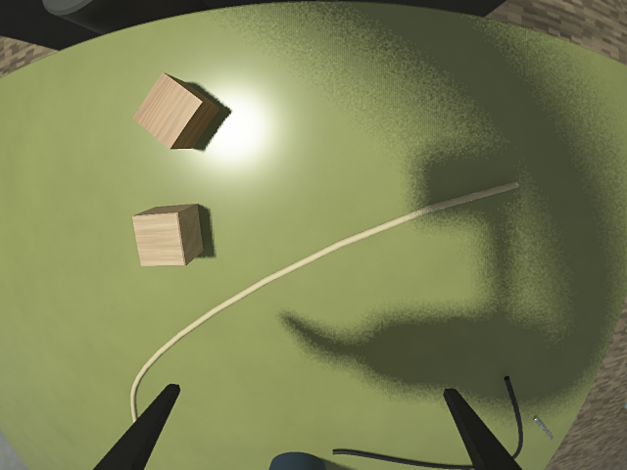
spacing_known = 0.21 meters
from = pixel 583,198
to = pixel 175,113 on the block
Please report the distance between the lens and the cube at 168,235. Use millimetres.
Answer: The camera is 127 mm from the cube at 168,235.
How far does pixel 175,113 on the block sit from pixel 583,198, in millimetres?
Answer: I get 210 mm.
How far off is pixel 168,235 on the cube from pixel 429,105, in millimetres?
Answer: 127 mm
